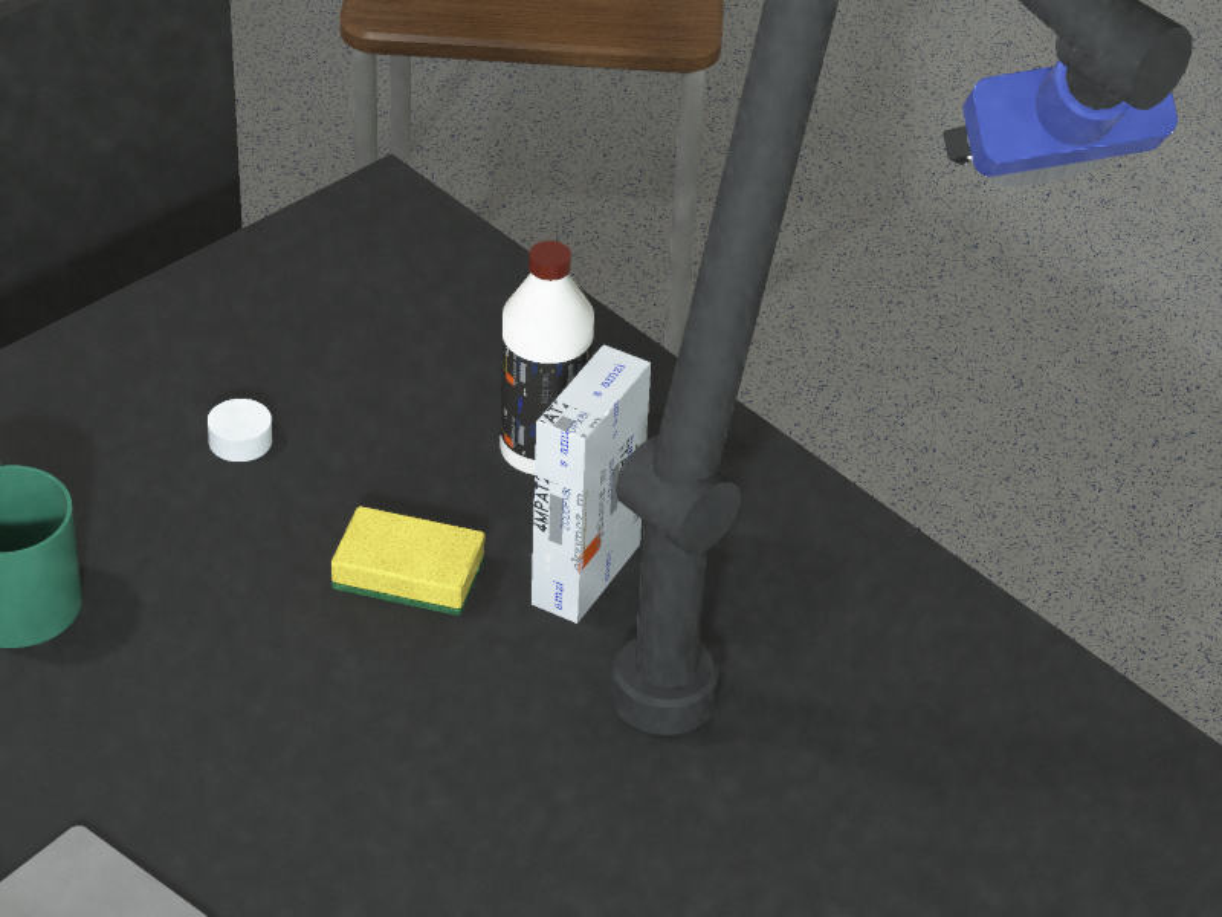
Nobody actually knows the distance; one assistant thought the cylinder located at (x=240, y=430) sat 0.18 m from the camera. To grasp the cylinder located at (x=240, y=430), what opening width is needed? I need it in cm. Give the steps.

Distance from the camera ≈ 232.0 cm
Edge pixels: (208, 430), (271, 430)
Span in the image = 271 − 208 = 63 px
Focal length ≈ 3100 px
Real span = distance from the camera × span in the image ÷ focal length = 232.0 × 63 ÷ 3100 = 4.7 cm
